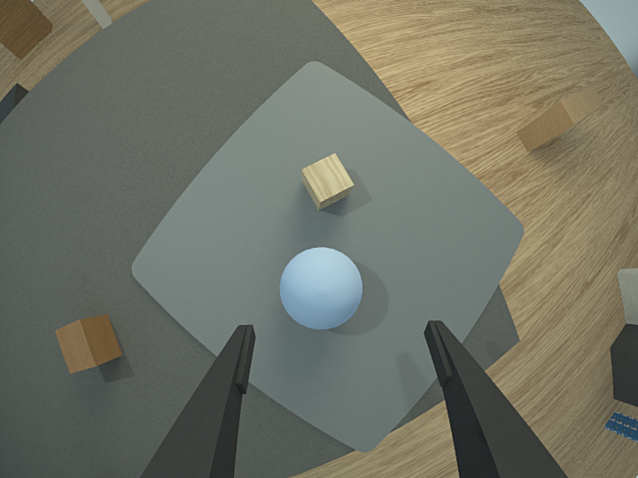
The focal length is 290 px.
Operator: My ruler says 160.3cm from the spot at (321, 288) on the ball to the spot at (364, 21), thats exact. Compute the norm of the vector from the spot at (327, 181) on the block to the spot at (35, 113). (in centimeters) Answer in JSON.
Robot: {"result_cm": 49.6}
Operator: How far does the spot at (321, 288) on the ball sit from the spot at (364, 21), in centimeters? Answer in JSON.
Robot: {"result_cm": 160.3}
